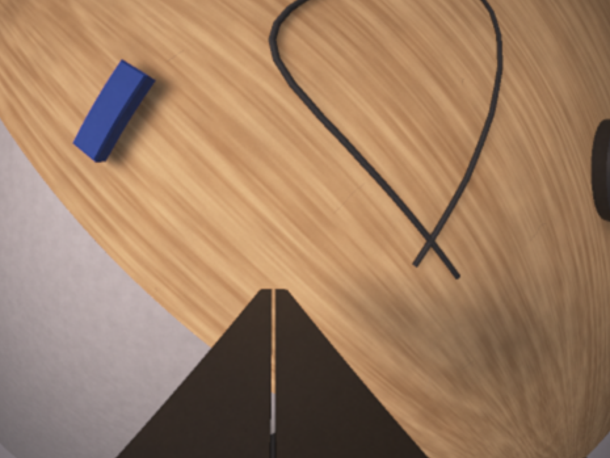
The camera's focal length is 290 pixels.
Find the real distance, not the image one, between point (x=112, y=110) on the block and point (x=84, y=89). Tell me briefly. Roughly 1.4 inches.
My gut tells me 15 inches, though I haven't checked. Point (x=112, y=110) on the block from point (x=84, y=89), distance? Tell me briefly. About 1.4 inches apart.
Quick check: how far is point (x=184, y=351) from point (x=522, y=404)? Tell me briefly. Somewhere around 50.3 inches.
